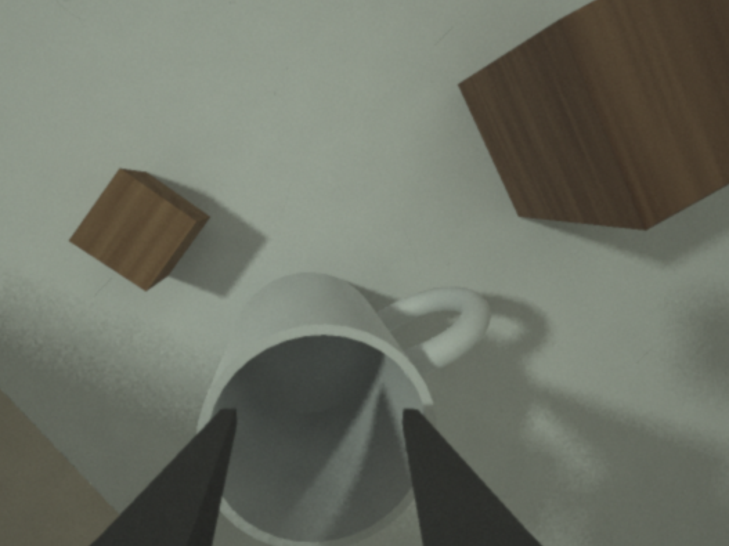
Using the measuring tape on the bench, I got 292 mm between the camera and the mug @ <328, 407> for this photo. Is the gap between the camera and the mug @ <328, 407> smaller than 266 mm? no
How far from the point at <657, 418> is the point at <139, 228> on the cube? approximately 348 mm
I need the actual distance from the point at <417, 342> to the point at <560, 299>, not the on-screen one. approximately 97 mm
